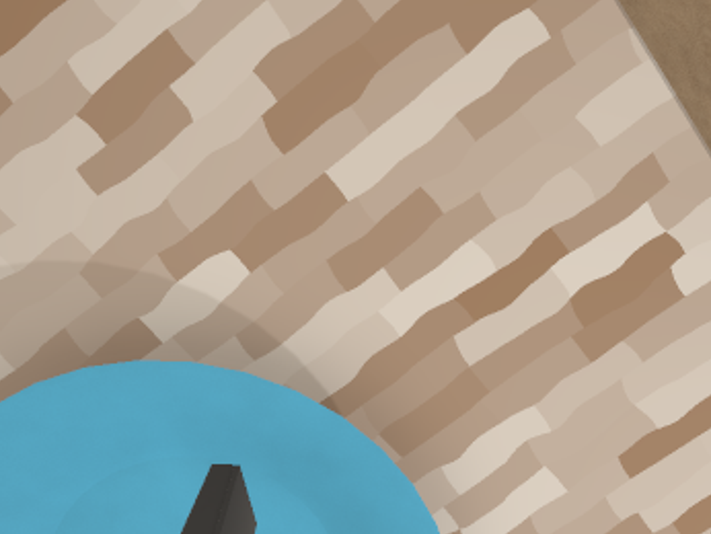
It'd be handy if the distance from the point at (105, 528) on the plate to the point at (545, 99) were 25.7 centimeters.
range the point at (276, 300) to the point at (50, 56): 11 centimeters
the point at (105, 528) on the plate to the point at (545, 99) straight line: 23.5 centimeters
